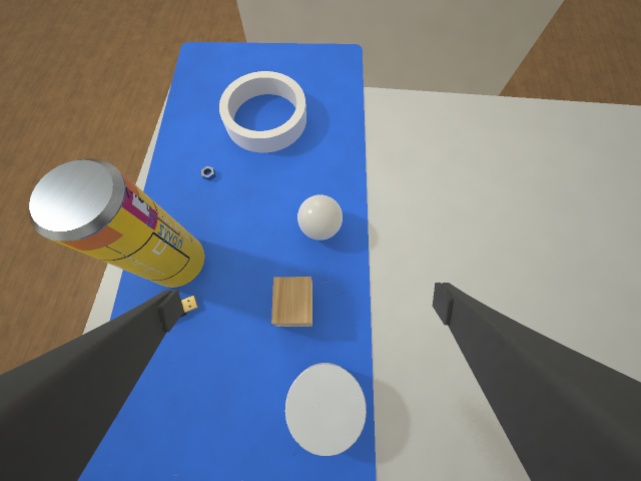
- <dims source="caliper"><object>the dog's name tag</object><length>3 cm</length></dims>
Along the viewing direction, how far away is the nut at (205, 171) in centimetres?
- around 32.5 cm
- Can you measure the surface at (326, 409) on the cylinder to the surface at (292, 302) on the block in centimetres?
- around 8.1 cm
